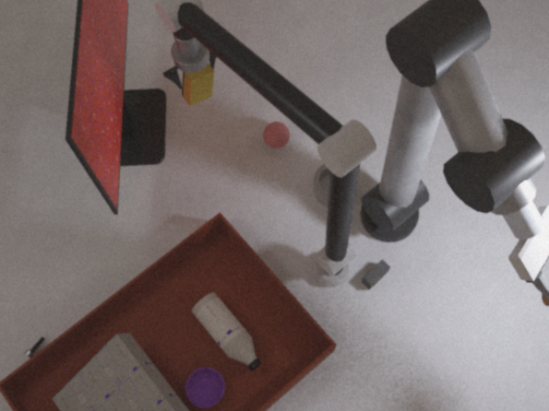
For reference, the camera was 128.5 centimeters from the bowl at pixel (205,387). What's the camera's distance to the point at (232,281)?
The camera is 136.7 centimeters from the point at (232,281).

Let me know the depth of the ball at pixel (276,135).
143.4 centimeters from the camera.

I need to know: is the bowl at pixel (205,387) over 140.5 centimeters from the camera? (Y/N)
N

